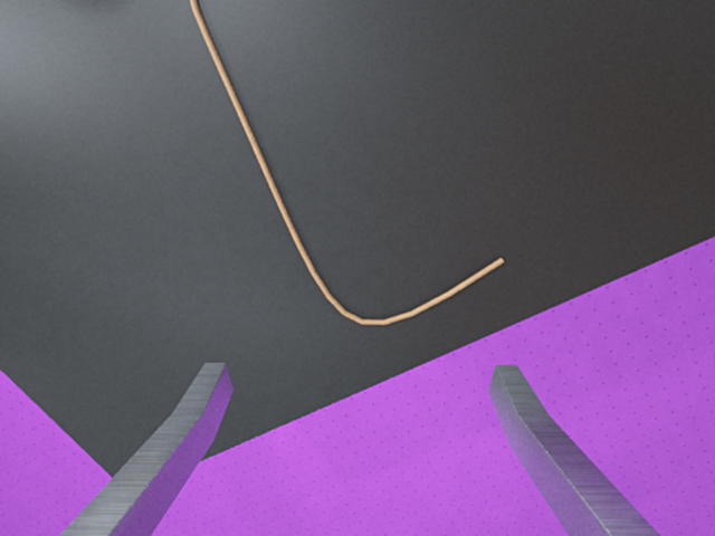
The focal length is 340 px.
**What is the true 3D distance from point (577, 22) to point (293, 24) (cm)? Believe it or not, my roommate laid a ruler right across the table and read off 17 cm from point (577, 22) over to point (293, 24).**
It's 17 cm.

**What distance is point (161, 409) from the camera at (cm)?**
31.7 cm from the camera.

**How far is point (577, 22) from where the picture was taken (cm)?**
Depth: 20.5 cm.

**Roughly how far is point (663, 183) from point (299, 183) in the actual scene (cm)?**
It comes to 24.7 cm.

